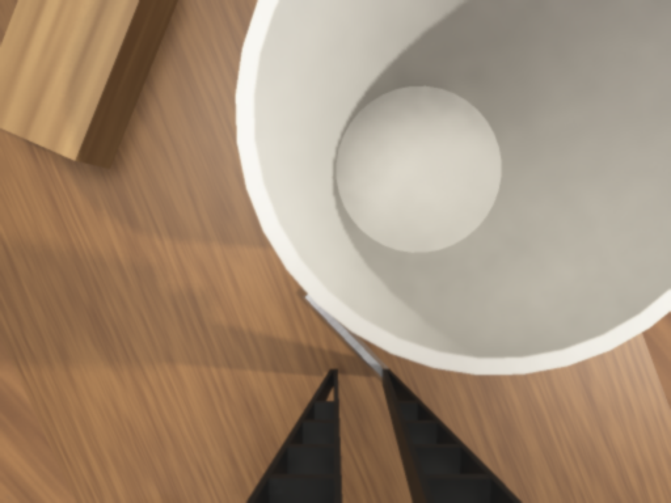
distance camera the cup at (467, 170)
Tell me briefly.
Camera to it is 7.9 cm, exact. According to the information above, 7.9 cm.
